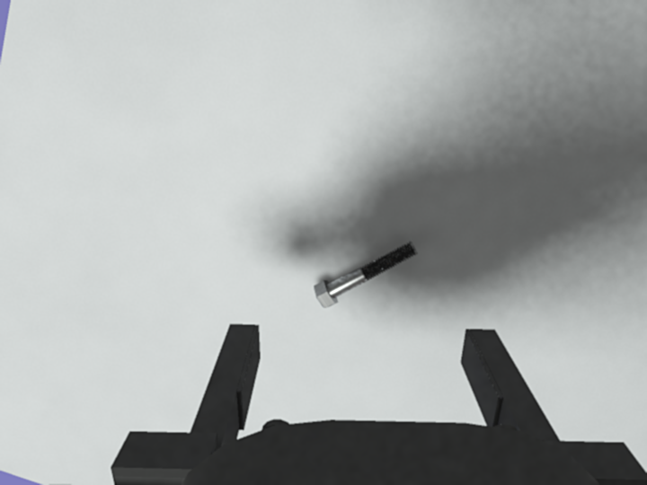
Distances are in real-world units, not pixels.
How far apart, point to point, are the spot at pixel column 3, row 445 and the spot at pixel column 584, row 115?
It comes to 28 cm.

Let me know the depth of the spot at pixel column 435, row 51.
Around 14.7 cm.

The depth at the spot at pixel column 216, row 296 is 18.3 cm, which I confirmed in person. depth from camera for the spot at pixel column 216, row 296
It's 18.3 cm away.

